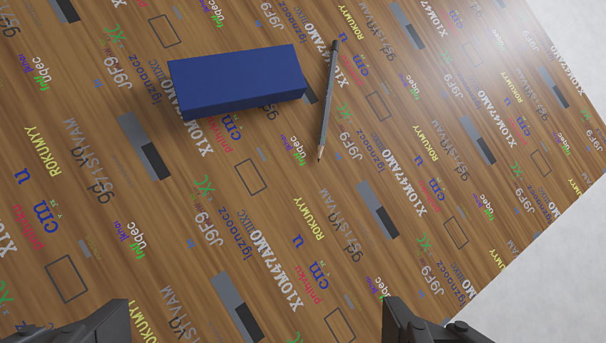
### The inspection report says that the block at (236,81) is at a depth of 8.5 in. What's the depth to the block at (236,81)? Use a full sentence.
The z-distance from the camera to the block at (236,81) is 8.5 in.

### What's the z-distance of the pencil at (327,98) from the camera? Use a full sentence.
The z-distance from the camera to the pencil at (327,98) is 9.8 in.

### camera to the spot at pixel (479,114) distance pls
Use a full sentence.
The scene depth at the spot at pixel (479,114) is 11.6 in.

